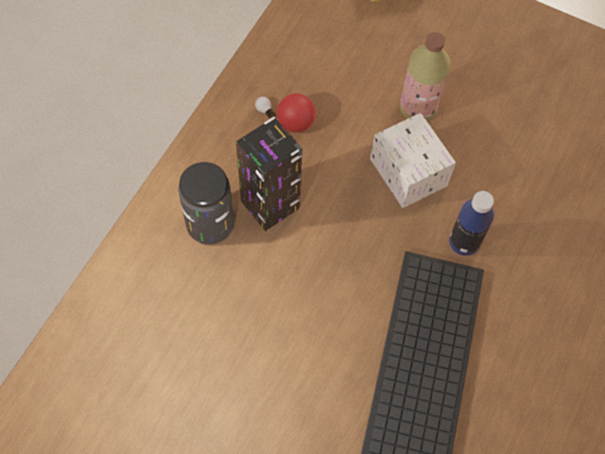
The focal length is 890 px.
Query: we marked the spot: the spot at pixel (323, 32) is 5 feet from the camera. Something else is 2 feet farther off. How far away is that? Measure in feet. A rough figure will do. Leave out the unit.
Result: 7
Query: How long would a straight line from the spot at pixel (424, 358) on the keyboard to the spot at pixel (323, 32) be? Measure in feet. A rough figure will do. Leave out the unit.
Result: 2
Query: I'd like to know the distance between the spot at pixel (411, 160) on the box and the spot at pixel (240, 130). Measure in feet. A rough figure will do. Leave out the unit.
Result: 1
